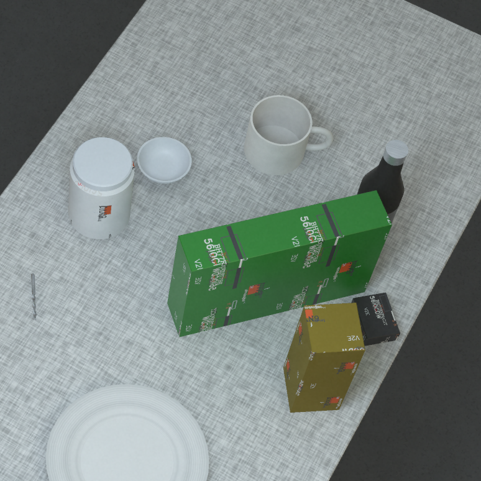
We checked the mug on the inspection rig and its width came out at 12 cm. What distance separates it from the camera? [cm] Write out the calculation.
Actual size = 12.0 cm, as given
Opposite edges: (252, 165), (307, 109)
Size in the image = √((307 - 252)² + (165 - 109)²) = 78 px
Focal length ≈ 1450 px
Depth = focal length · actual size / size in the image = 1450 · 12.0 / 78 = 223.1 cm
